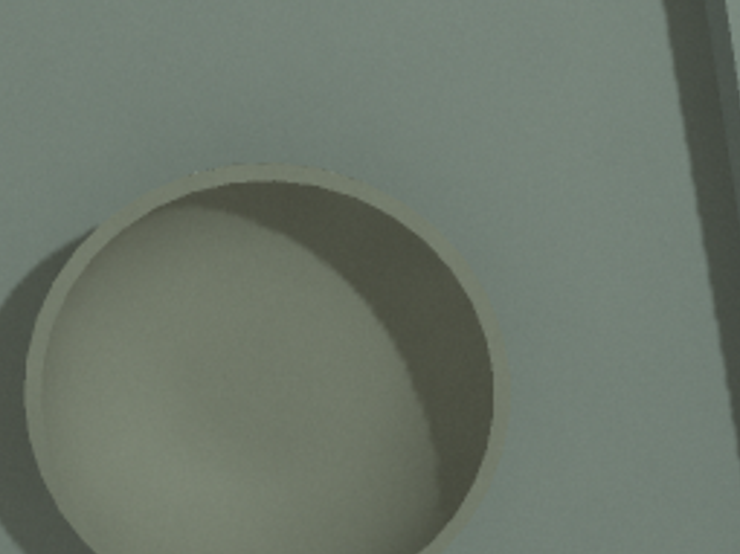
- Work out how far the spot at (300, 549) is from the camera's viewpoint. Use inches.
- 10 inches
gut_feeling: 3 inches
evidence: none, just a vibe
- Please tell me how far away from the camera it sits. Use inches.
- 10 inches
